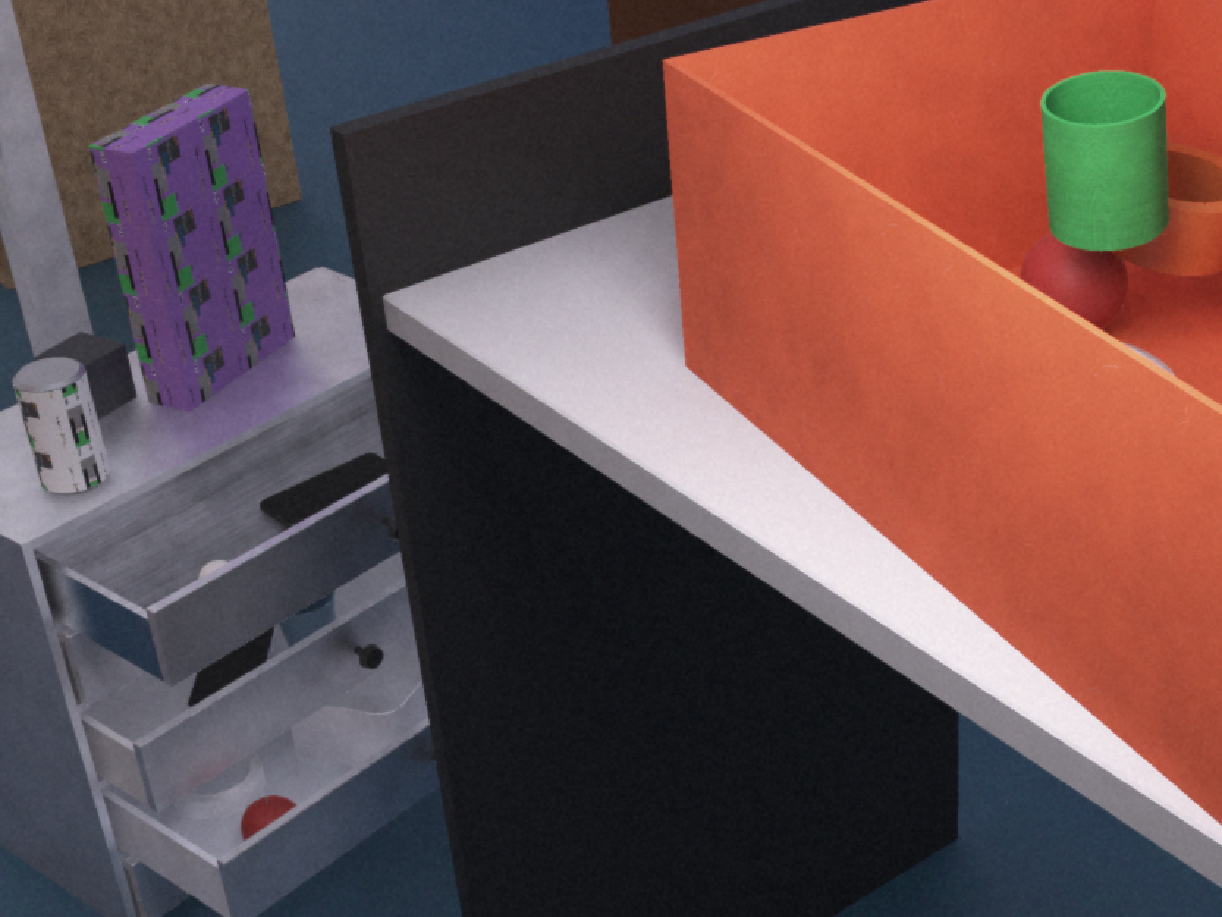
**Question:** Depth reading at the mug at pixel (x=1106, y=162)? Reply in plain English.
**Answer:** The camera is separated from the mug at pixel (x=1106, y=162) by 1.25 m.

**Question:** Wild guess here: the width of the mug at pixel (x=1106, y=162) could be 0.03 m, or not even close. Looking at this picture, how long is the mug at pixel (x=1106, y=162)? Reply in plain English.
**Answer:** Along its longest axis, the mug at pixel (x=1106, y=162) measures 0.12 m.

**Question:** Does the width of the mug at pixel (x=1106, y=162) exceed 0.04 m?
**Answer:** Yes.

